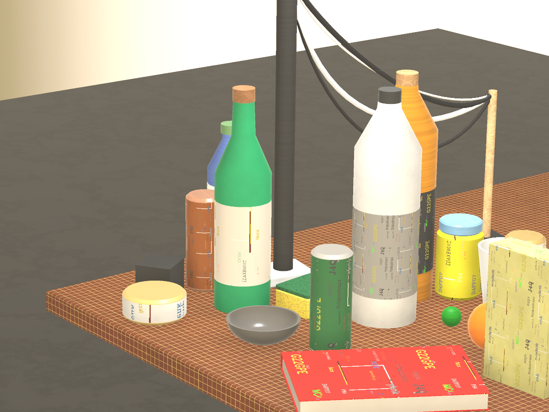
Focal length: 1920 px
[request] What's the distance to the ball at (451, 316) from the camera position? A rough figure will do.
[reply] 8 feet.
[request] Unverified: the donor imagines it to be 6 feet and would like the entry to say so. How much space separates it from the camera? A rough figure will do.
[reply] 8 feet.
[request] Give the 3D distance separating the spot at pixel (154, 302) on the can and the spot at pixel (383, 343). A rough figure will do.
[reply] 1 foot.
